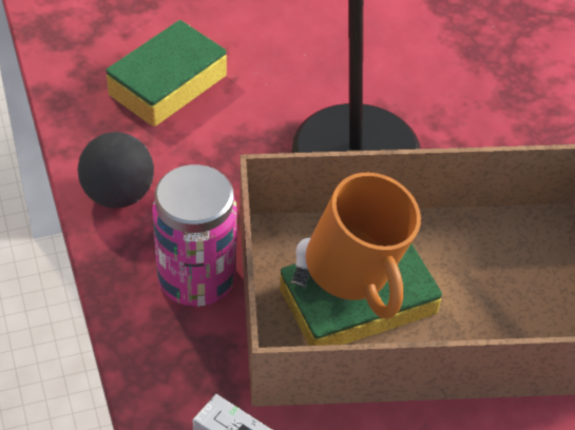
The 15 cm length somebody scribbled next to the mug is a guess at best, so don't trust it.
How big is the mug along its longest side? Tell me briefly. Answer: The longest visible dimension of the mug is 10 cm.
